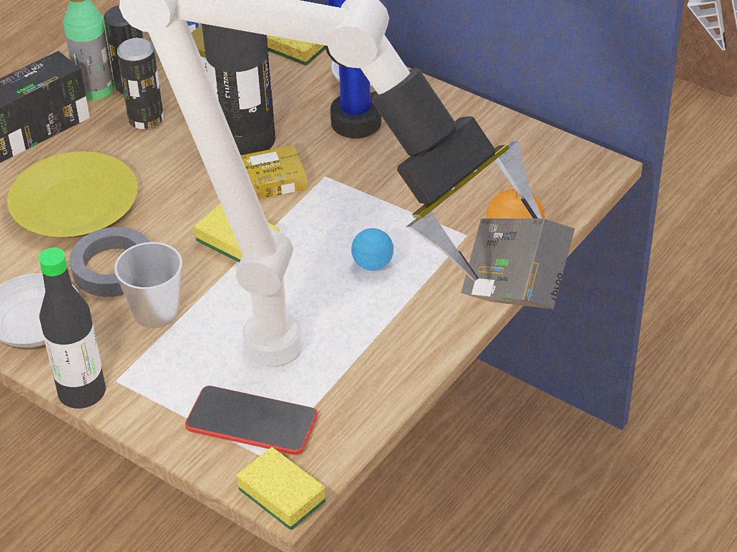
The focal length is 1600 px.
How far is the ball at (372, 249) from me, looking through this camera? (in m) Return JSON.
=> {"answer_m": 2.11}
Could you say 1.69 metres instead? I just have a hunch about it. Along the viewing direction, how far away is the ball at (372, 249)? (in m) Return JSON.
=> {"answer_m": 2.11}
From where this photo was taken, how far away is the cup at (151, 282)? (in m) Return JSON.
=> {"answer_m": 2.11}
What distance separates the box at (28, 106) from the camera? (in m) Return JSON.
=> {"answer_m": 2.31}
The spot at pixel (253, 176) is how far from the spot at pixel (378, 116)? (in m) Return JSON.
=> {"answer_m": 0.22}
